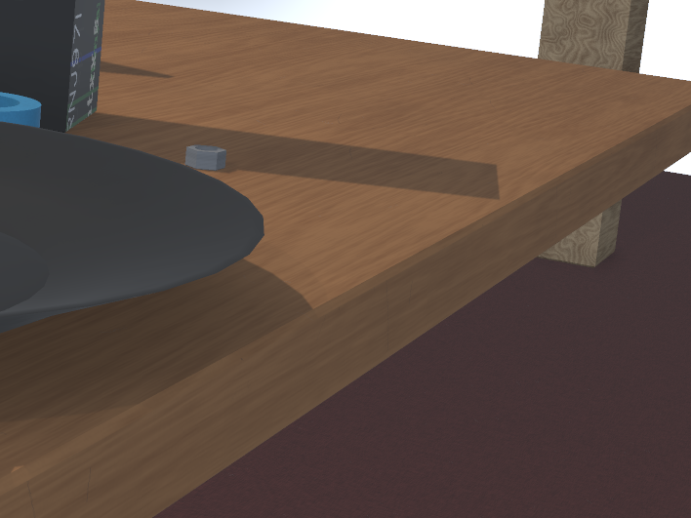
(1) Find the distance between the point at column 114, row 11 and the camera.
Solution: 1140mm
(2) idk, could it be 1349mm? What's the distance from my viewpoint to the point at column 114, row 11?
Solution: 1140mm
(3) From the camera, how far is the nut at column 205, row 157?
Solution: 645mm
